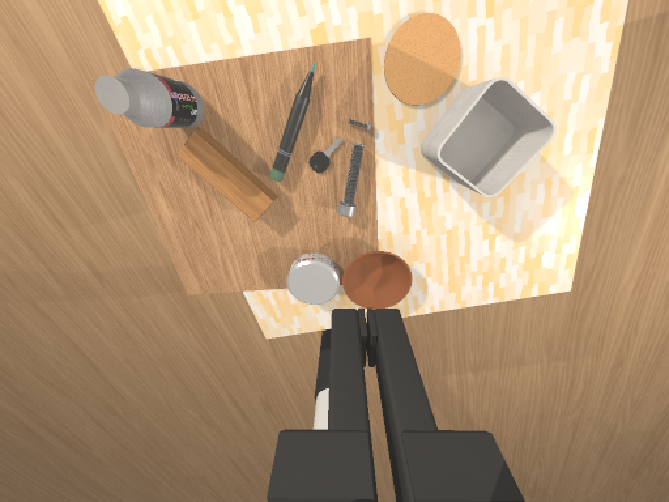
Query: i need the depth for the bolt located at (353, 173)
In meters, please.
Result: 0.331 m
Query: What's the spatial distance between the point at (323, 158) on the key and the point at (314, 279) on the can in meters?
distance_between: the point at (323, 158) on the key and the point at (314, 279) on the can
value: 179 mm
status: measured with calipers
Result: 0.179 m
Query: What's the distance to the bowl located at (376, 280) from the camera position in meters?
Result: 0.424 m
